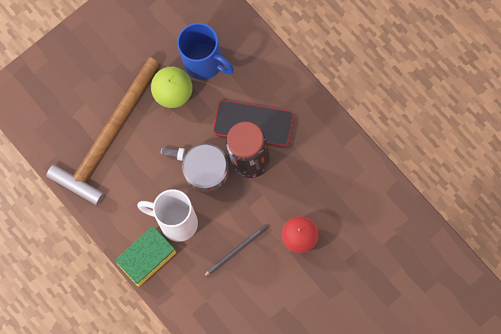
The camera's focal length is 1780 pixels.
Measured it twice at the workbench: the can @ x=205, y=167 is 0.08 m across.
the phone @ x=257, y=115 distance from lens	3.11 m
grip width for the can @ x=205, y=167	0.08 m
